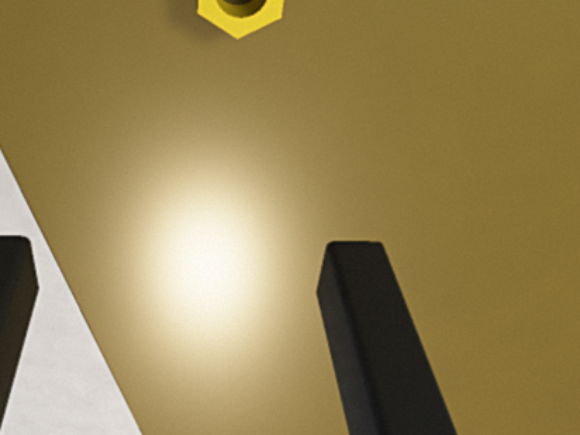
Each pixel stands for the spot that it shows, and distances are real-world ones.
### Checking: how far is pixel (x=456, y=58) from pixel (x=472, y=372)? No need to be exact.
My estimate is 26 centimeters.

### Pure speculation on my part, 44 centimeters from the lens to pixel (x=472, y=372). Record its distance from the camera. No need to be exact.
Maybe 48 centimeters.

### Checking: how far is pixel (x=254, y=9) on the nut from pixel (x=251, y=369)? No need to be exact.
About 27 centimeters.

